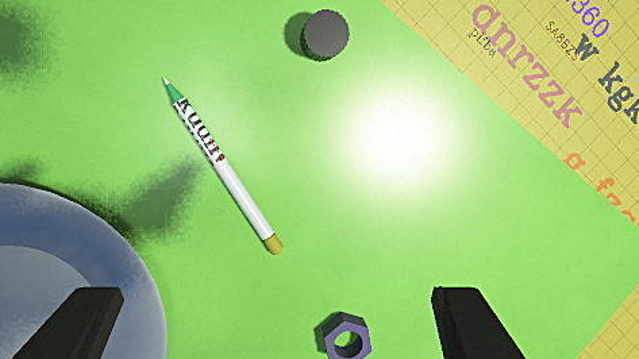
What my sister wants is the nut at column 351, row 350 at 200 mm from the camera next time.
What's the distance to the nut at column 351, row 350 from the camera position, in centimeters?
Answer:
around 27.4 cm
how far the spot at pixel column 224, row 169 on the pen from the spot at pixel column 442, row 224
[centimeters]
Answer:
around 13 cm
